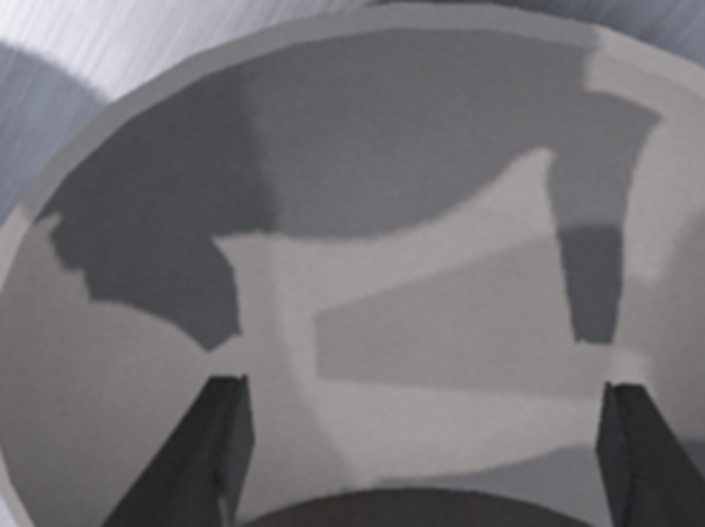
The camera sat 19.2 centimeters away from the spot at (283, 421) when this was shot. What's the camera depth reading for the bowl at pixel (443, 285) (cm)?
17.1 centimeters from the camera.
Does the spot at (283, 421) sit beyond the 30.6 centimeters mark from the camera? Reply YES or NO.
NO
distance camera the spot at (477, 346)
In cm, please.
That's 17.8 centimeters.
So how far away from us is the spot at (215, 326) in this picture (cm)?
17.8 centimeters.
